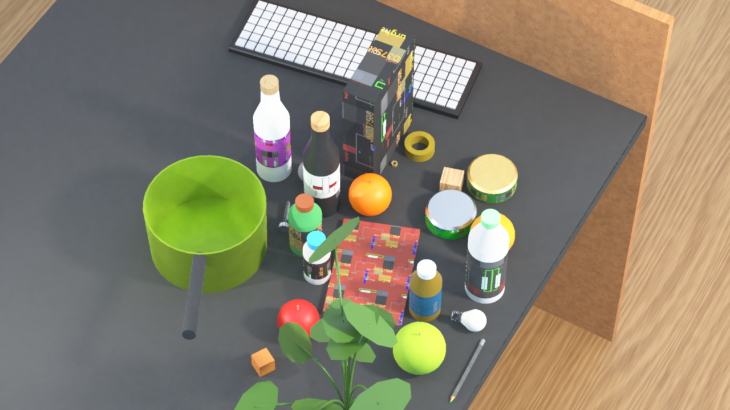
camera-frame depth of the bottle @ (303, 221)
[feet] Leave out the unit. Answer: 10.9
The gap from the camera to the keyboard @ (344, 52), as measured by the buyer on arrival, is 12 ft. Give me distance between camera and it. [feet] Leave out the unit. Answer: 12
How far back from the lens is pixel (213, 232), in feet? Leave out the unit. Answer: 11.3
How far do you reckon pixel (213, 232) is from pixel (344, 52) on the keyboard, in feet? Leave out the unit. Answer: 1.5
